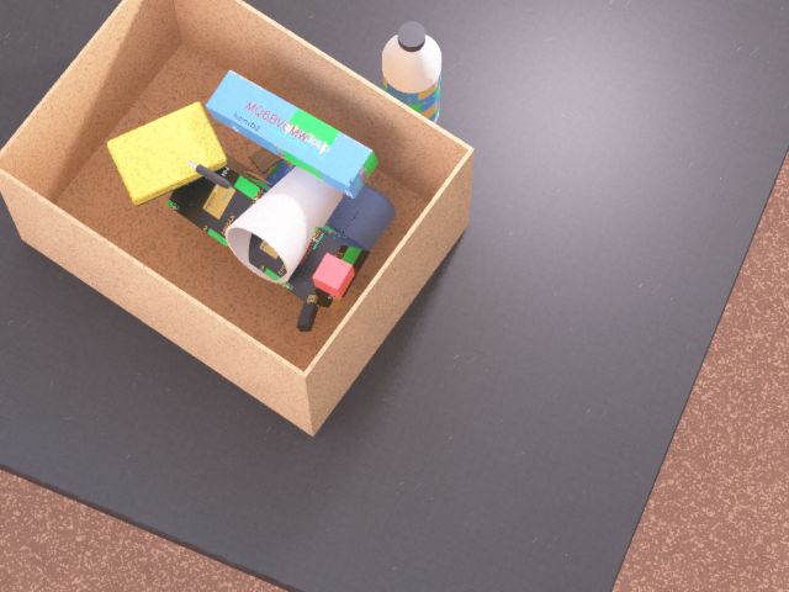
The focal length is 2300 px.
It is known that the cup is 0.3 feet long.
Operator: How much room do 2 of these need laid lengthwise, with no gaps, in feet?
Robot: 0.6
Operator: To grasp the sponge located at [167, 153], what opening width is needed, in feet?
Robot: 0.2
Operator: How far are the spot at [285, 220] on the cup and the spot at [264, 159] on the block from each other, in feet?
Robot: 0.4
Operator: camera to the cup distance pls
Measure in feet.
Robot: 5.9
